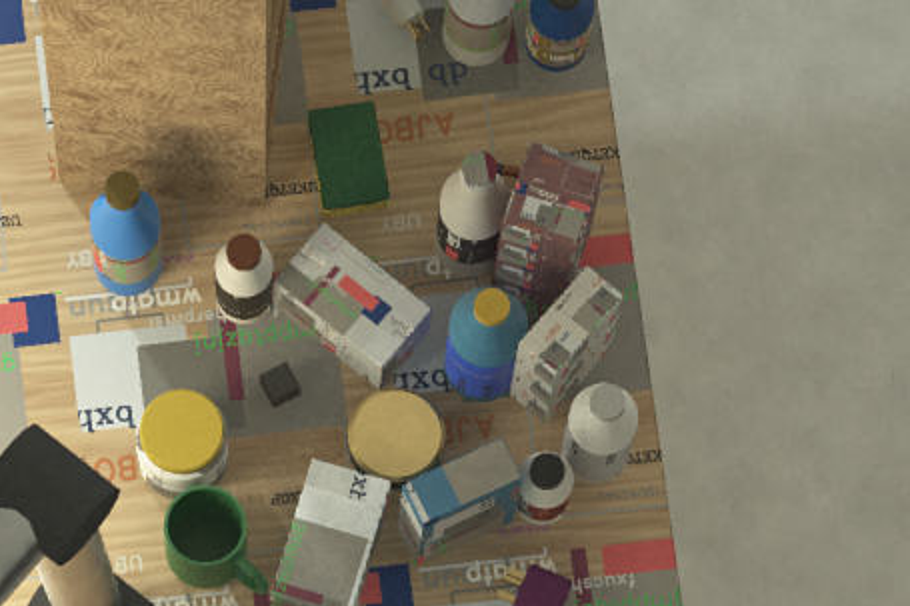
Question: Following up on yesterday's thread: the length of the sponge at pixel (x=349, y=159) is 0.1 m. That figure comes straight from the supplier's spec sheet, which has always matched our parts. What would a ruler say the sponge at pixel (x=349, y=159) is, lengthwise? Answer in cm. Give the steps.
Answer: True span ≈ 10.0 cm (your figure)
Answer: 10.0 cm
